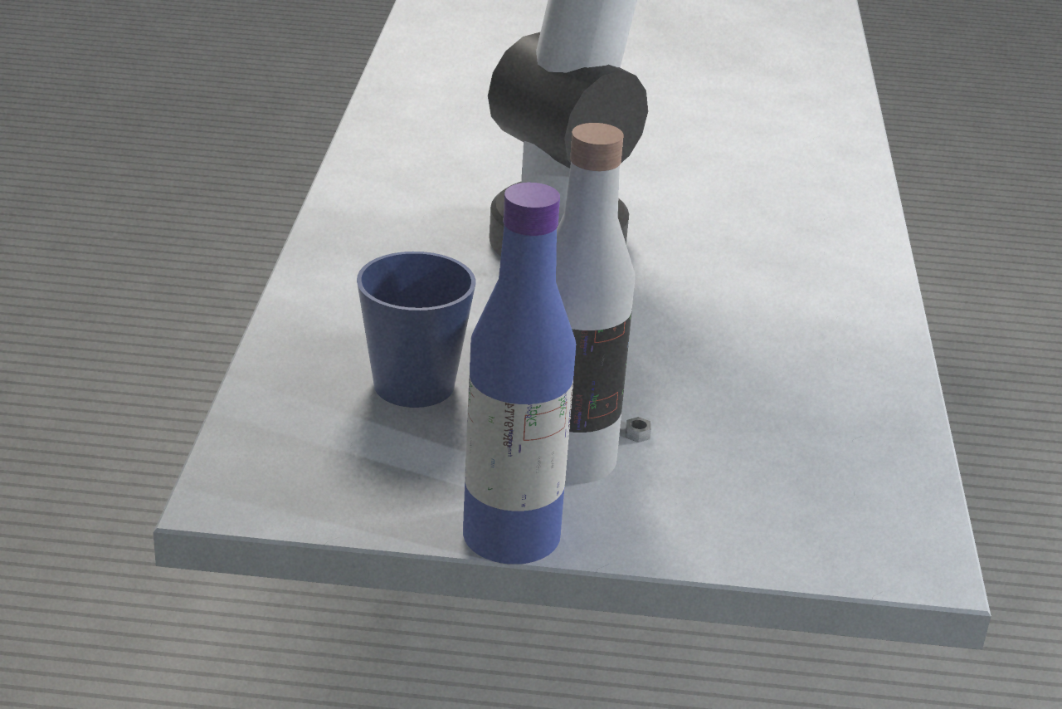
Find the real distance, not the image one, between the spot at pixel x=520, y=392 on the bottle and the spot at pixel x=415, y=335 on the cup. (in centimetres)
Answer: about 17.8cm
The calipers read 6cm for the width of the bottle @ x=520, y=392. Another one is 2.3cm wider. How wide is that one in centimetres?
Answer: 8.3cm
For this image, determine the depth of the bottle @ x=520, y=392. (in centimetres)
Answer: about 96.6cm
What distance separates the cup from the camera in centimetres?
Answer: about 113.2cm
